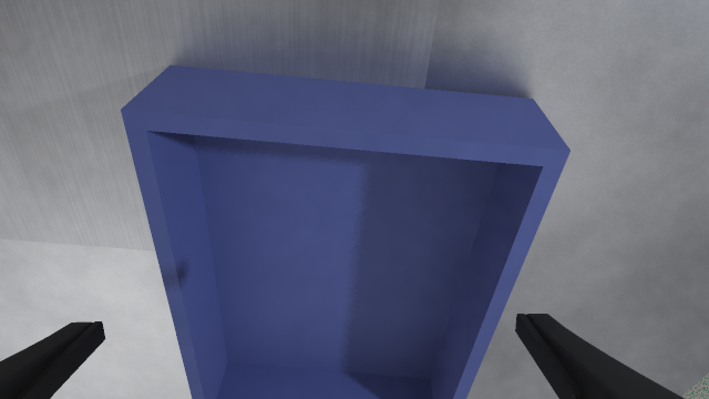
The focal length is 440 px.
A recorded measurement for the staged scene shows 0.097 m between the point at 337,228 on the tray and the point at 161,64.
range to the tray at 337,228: 0.201 m.
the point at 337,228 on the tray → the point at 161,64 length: 0.097 m.
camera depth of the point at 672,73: 0.158 m.
